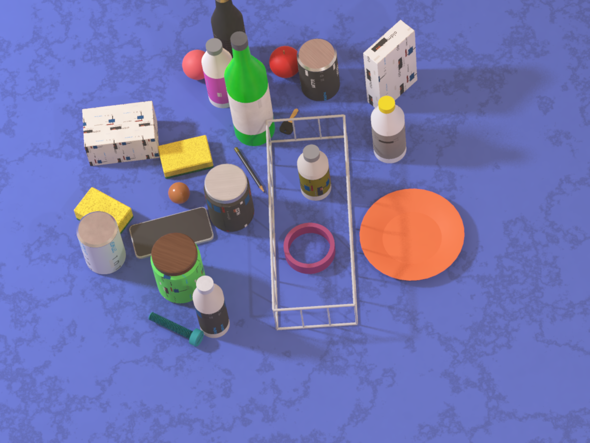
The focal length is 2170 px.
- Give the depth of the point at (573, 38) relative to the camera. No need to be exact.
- around 4.1m
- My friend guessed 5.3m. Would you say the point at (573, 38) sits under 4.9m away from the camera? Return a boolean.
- true
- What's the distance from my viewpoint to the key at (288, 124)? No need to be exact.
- around 4m
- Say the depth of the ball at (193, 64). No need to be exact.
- around 4.1m
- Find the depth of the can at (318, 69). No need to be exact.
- around 4m
